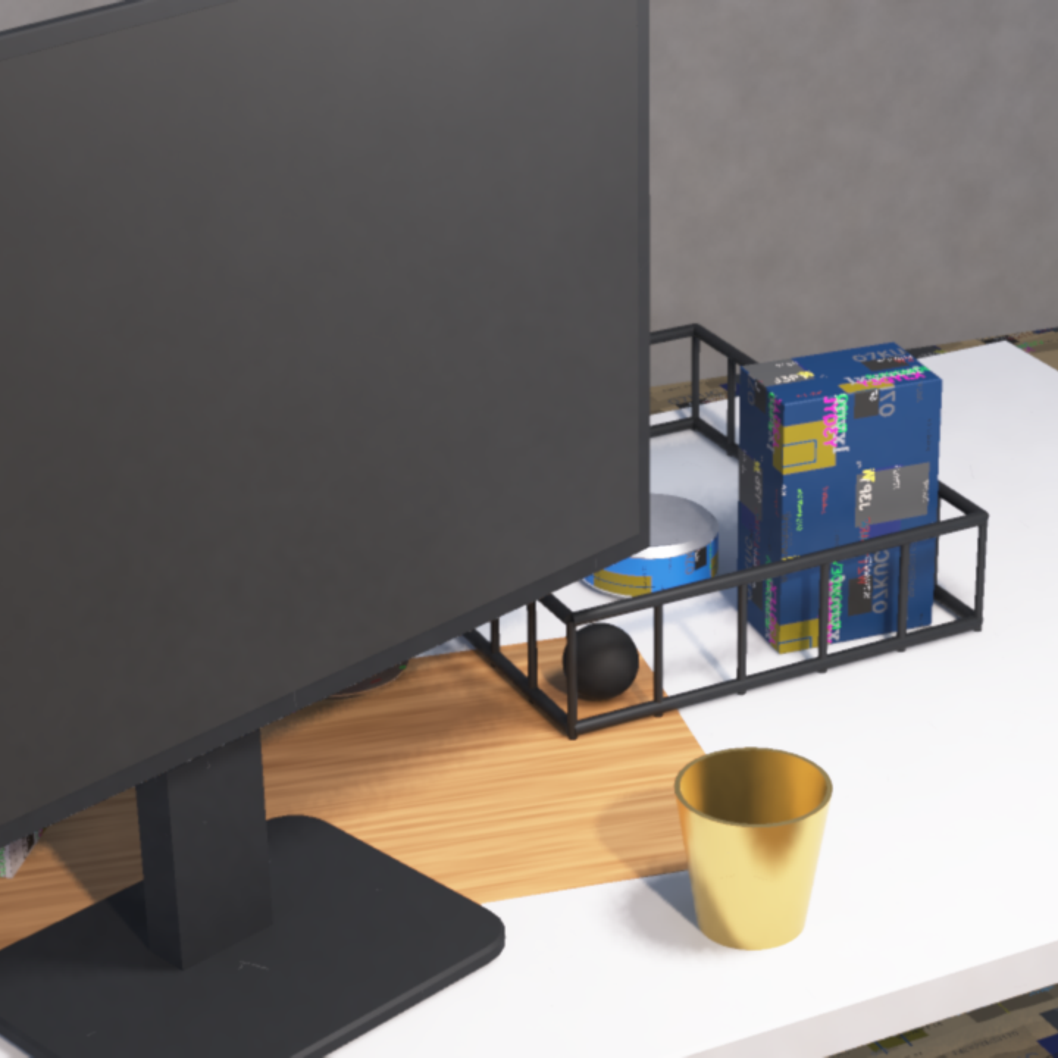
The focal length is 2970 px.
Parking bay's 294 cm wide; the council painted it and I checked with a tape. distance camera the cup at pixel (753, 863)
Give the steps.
True size ≈ 9.9 cm
Edges: (753, 747), (753, 949)
Size in pixels = 949 - 747 = 202 px
Depth = focal length · true size / size in pixels = 2970 · 9.9 / 202 = 145.6 cm
